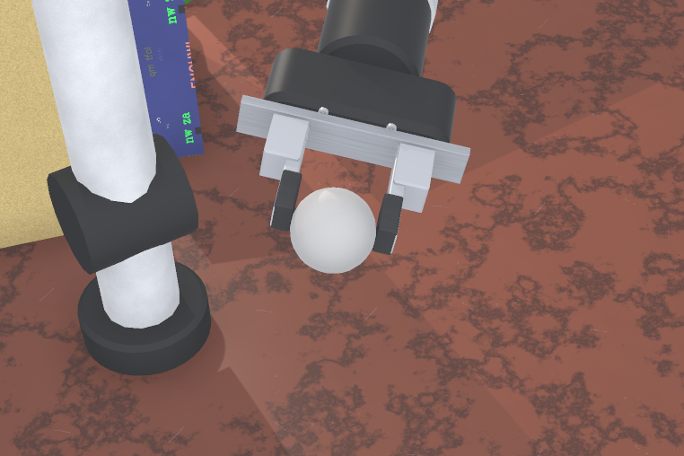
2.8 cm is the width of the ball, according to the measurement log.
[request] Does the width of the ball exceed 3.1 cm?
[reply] Nope
